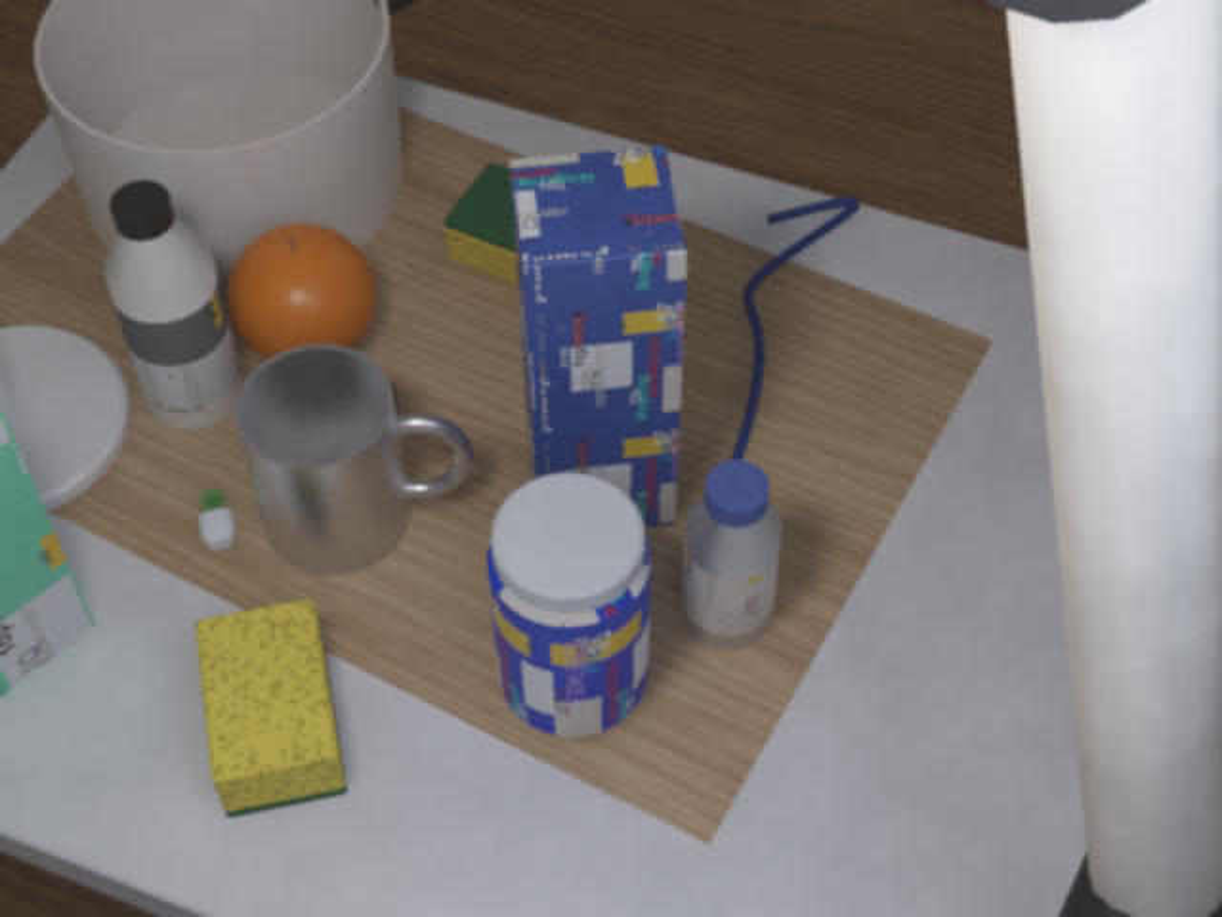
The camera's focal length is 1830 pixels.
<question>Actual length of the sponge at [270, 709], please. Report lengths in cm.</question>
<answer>9.6 centimeters.</answer>
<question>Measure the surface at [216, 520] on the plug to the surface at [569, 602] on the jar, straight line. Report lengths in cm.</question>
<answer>25 centimeters.</answer>
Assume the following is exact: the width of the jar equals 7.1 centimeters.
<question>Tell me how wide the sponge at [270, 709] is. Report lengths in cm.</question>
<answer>5.9 centimeters.</answer>
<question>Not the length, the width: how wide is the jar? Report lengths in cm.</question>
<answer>7.1 centimeters.</answer>
